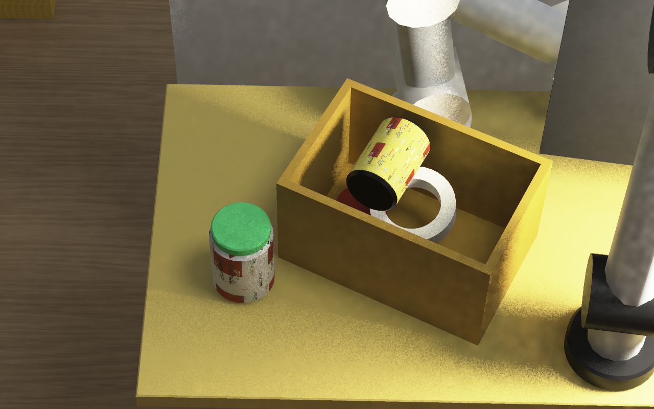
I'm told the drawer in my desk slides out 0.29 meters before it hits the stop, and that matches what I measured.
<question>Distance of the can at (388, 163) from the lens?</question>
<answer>About 2.02 meters.</answer>
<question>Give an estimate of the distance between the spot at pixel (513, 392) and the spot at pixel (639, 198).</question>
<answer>About 0.38 meters.</answer>
